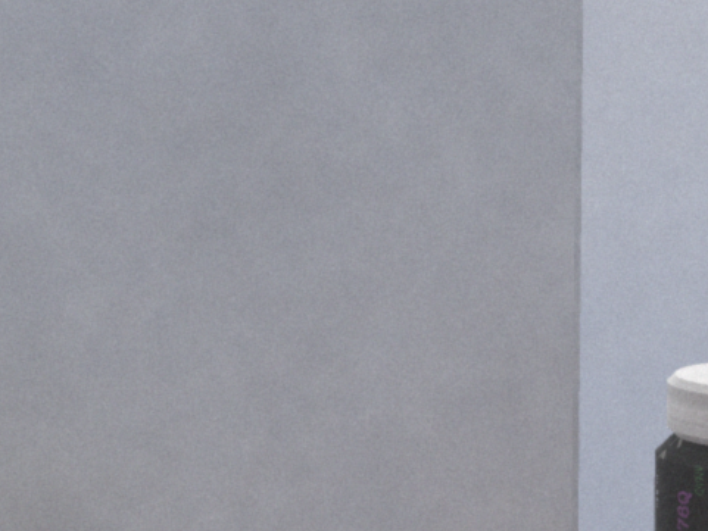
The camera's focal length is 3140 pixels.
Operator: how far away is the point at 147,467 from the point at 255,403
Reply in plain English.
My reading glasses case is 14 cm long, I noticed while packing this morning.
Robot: It comes to 3 cm.
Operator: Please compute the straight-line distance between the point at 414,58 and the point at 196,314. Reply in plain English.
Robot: My estimate is 8 cm.
